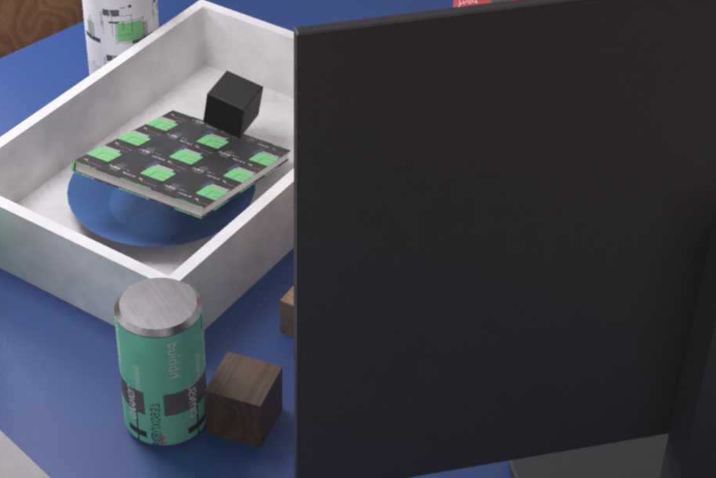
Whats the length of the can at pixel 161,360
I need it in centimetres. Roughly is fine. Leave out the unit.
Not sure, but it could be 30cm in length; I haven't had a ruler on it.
13
